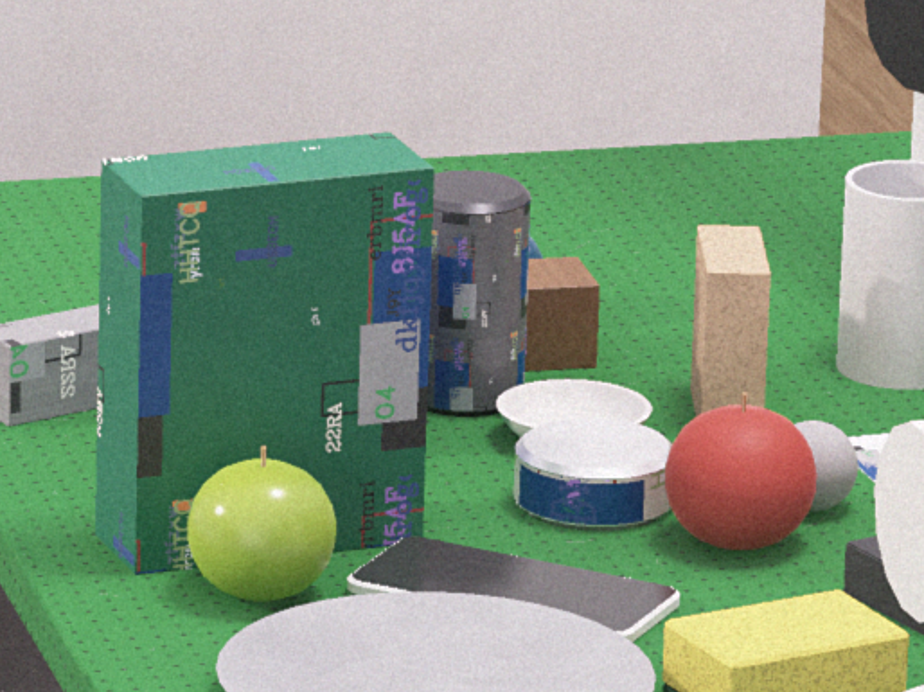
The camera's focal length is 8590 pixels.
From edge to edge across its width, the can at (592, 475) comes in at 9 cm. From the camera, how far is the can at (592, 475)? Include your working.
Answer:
True size ≈ 9.0 cm (your figure)
Edge pixels: (515, 475), (664, 475)
Apparent size = 664 - 515 = 149 px
Depth = focal length · true size / apparent size = 8590 · 9.0 / 149 = 518.9 cm
